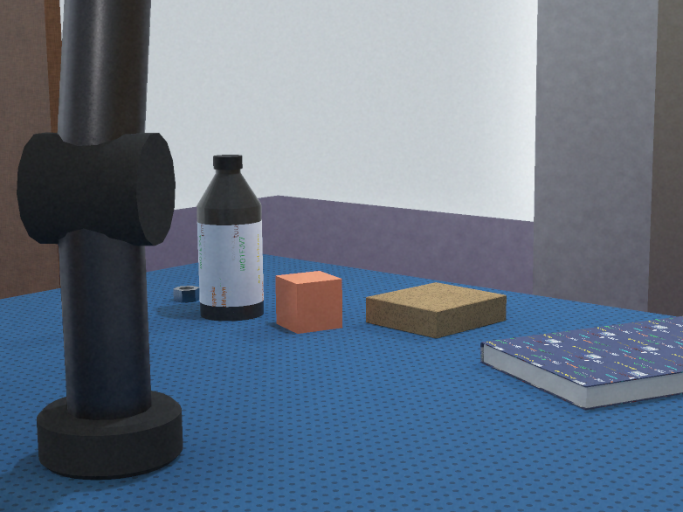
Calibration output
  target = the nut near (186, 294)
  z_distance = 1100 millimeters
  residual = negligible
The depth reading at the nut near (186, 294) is 1100 millimeters.
